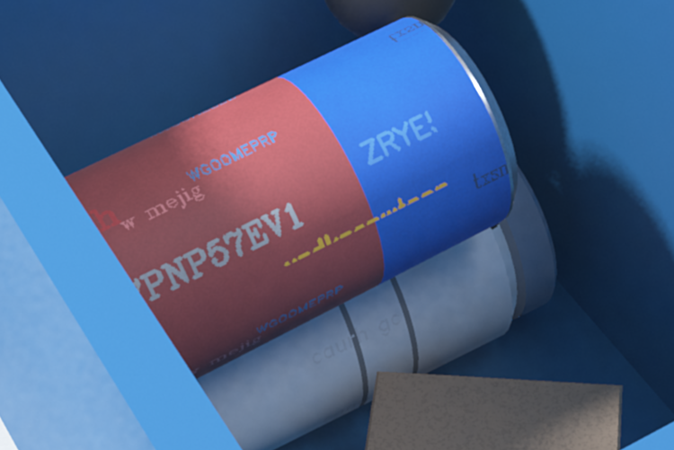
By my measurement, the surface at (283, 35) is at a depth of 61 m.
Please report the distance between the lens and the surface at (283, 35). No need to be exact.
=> That 61 m doesn't fit this picture. I'd estimate 61 centimeters.
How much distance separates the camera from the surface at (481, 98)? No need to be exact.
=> About 51 centimeters.
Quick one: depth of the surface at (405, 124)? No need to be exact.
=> It's about 50 centimeters away.
